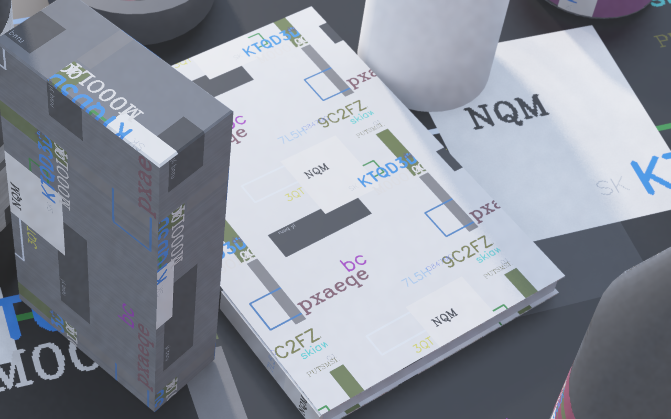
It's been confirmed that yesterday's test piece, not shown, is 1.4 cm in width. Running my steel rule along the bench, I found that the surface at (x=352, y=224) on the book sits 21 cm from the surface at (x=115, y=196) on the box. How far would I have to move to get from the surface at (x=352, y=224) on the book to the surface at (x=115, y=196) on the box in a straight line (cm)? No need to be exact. Going straight from the surface at (x=352, y=224) on the book to the surface at (x=115, y=196) on the box covers 21 cm.
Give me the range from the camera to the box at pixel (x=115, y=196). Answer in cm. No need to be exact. The distance between the lens and the box at pixel (x=115, y=196) is 66 cm.
